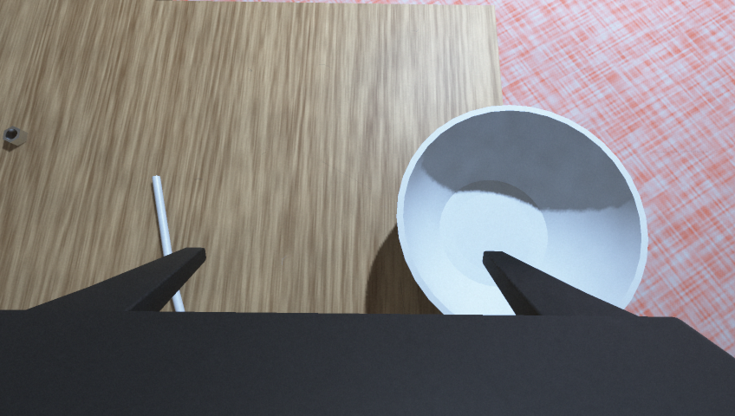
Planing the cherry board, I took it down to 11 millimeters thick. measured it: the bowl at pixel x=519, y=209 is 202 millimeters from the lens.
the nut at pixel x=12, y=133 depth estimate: 216 millimeters
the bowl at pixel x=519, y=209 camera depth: 202 millimeters
